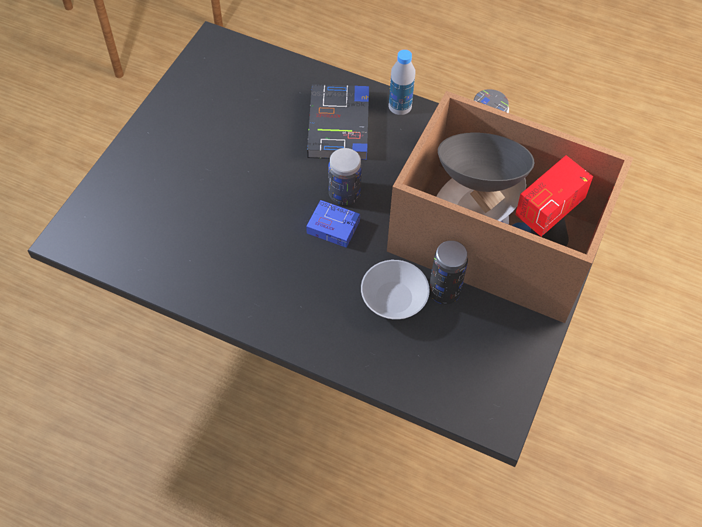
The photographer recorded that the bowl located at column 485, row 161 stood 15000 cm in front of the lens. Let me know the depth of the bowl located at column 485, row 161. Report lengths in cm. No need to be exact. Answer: I think there's been a mix-up: it looks like 179 cm, not 15000 cm.
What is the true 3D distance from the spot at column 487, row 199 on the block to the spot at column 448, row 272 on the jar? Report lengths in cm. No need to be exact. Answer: 17 cm
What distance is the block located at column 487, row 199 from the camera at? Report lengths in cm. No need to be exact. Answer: 175 cm
